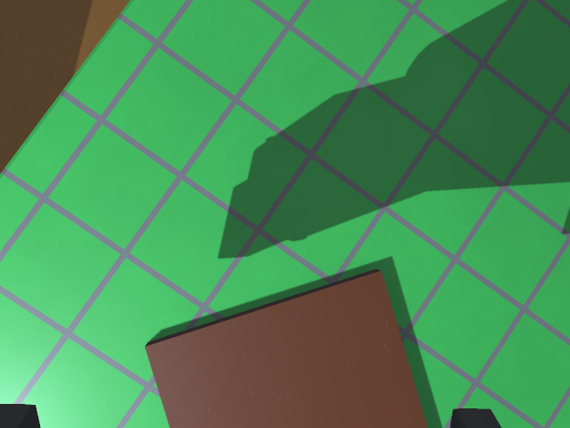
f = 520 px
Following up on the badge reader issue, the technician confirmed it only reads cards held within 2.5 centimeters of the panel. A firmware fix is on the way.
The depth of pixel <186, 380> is 21.5 centimeters.
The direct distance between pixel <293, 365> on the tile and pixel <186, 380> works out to 4.4 centimeters.
